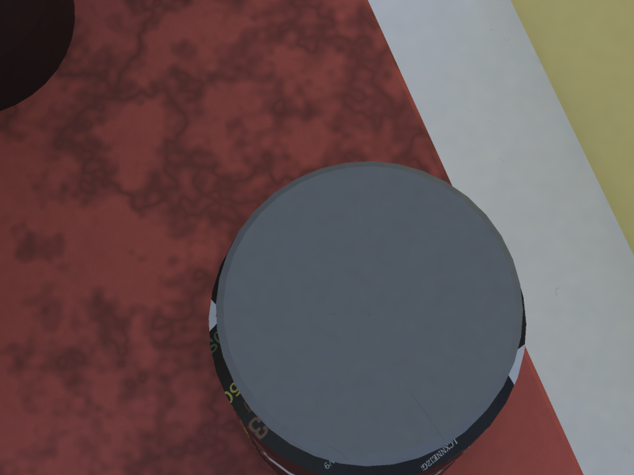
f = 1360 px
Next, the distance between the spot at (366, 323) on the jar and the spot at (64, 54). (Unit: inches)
8.3in

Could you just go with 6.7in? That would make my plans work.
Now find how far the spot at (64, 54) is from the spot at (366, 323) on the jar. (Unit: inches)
8.3in

